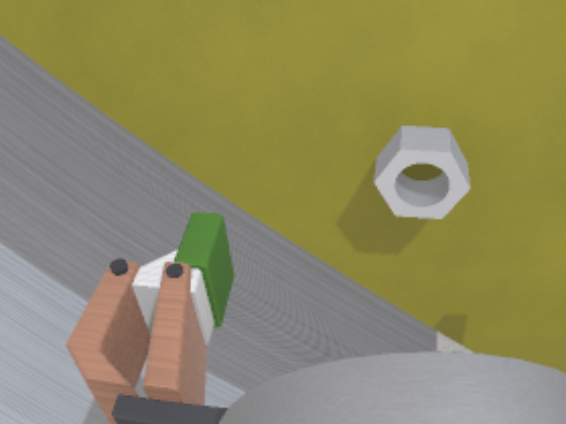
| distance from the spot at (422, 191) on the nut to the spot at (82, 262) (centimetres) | 39.3 |
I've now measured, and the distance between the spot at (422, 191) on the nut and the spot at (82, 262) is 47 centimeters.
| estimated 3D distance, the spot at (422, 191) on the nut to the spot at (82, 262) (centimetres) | 47 |
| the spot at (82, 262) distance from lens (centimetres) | 60.7 |
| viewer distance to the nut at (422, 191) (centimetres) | 22.4 |
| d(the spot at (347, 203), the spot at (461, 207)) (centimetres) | 4.7 |
